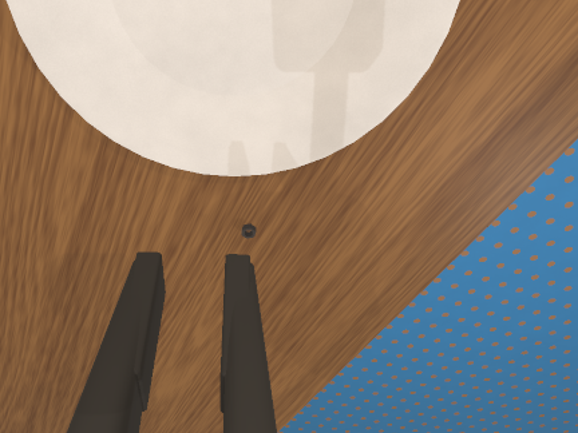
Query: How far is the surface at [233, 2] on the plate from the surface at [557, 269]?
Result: 1329 millimeters
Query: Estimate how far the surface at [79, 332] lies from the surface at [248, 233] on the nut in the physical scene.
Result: 198 millimeters
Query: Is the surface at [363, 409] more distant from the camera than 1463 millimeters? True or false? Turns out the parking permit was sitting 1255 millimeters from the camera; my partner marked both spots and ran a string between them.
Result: true
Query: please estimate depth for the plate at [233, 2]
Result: 243 millimeters
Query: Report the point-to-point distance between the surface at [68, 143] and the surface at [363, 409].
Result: 1714 millimeters
